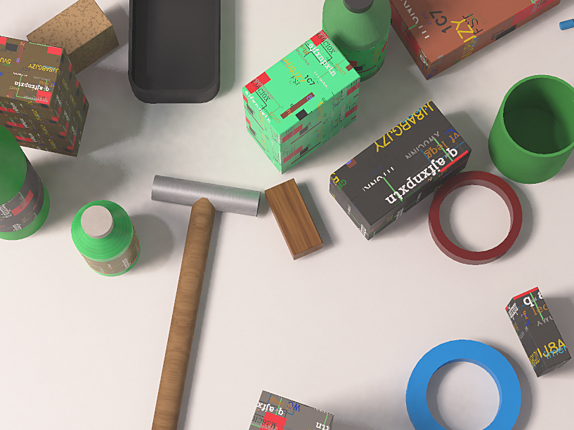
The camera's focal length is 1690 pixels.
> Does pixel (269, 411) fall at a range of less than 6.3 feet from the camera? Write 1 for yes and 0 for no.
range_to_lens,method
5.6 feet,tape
1
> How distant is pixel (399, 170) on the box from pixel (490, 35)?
About 0.7 feet
